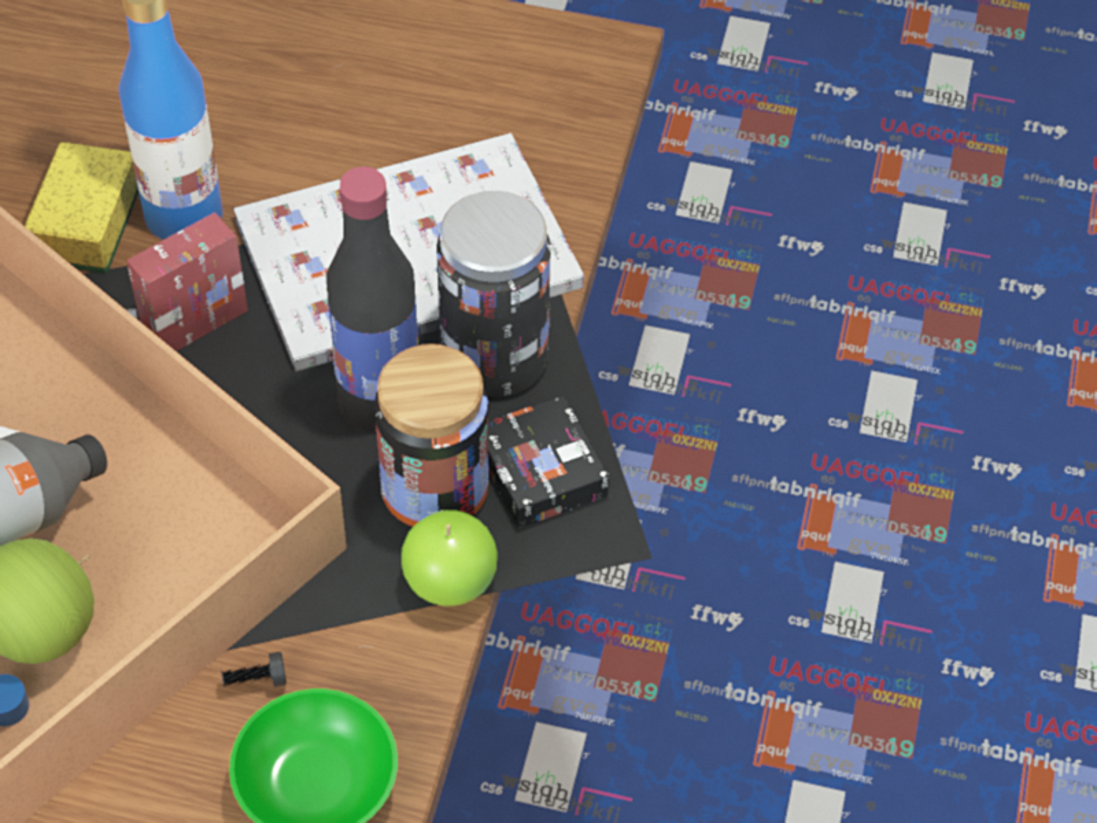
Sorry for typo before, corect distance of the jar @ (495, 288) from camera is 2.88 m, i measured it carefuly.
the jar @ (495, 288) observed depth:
2.88 m
